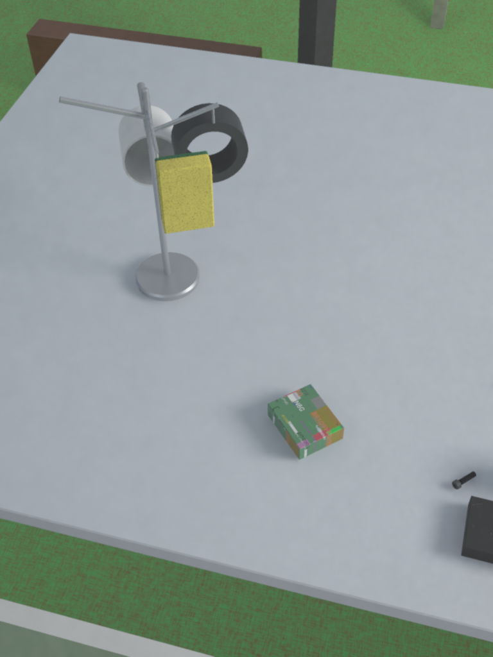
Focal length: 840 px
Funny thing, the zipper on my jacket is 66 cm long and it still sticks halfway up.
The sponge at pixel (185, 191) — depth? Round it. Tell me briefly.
Roughly 108 cm from the viewpoint.
